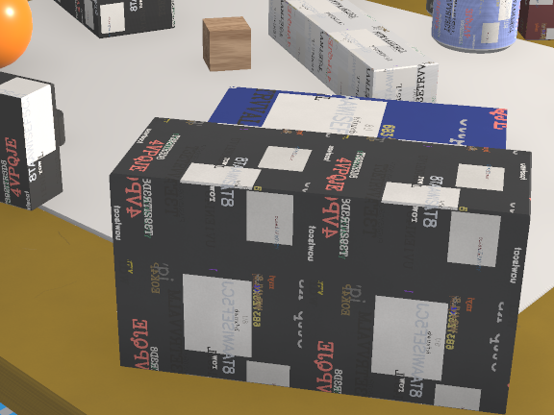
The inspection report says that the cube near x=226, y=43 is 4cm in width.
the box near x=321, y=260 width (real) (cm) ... 13
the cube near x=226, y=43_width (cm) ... 4
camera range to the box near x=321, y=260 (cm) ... 55.2
